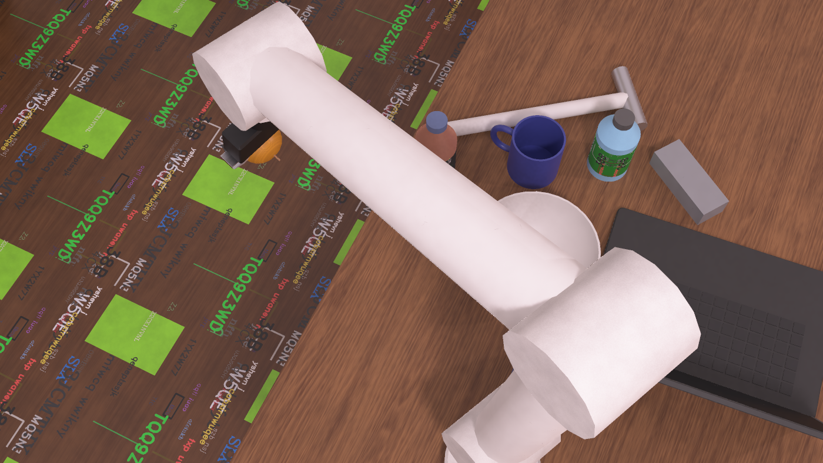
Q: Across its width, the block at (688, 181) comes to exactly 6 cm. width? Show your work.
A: Actual size = 6.0 cm (your figure)
Answer: 6.0 cm
